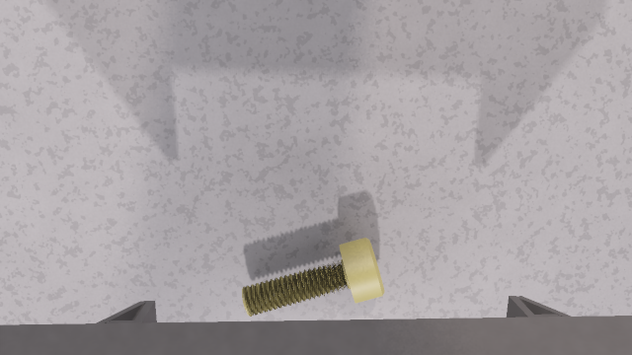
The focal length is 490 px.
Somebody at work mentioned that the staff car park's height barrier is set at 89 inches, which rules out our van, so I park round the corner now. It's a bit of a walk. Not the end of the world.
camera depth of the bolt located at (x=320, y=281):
6 inches
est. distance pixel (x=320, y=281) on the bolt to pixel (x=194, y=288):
2 inches
